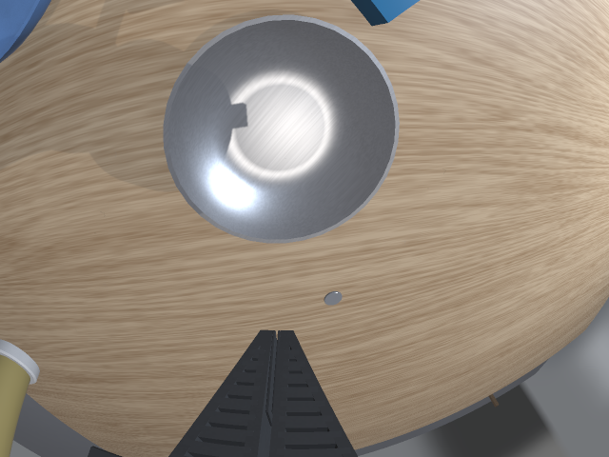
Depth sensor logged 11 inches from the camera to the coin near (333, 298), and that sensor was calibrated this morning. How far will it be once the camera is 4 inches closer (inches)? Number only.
7
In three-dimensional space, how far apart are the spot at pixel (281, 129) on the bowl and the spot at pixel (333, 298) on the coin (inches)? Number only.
6.7
